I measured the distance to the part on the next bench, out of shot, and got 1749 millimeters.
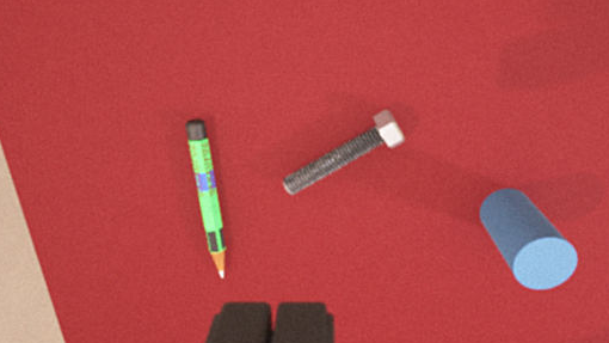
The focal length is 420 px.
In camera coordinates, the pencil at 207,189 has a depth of 210 millimeters.
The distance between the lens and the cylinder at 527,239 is 168 millimeters.
